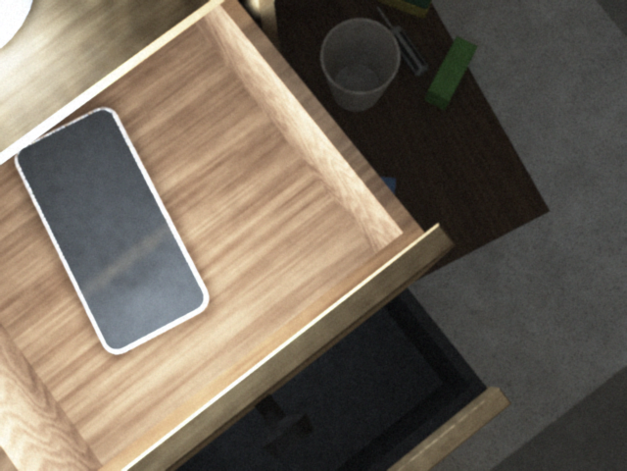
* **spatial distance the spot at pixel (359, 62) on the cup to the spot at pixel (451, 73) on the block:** 0.115 m.
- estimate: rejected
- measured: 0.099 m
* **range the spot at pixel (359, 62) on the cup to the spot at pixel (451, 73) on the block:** 0.099 m.
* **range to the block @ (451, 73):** 0.869 m.
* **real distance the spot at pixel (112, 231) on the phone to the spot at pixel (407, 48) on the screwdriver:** 0.531 m.
